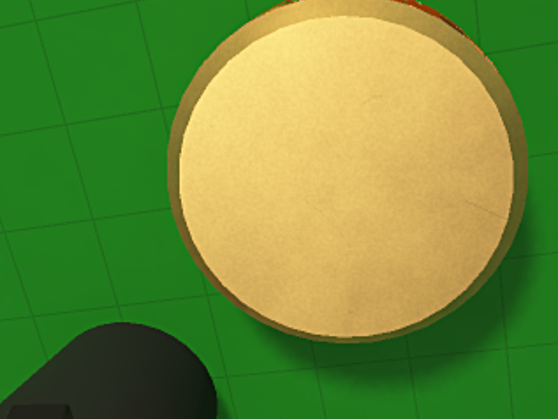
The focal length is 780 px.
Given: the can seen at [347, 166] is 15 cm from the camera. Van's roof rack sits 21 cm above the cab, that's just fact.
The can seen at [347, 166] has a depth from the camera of 15 cm.
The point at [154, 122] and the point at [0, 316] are 6.9 cm apart.
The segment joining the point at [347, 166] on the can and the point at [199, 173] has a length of 2.9 cm.
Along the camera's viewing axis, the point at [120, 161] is 18.7 cm out.
